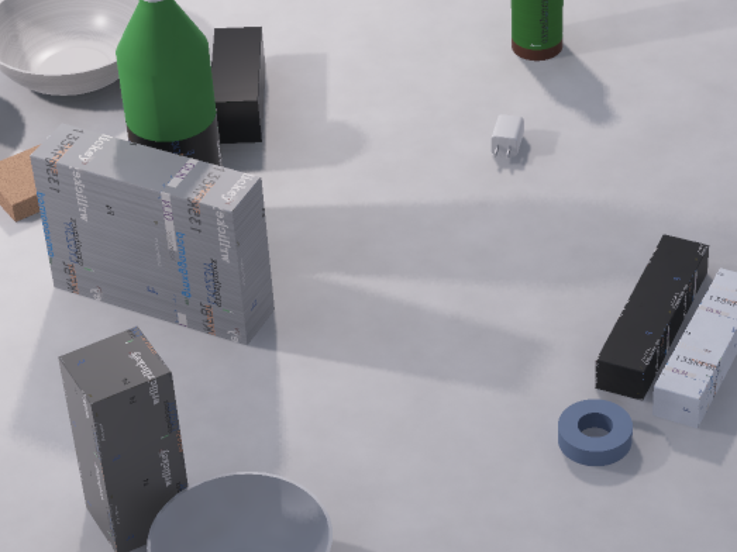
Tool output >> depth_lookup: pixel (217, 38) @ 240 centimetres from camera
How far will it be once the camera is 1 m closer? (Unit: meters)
1.4

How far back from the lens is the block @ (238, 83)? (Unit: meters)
2.34

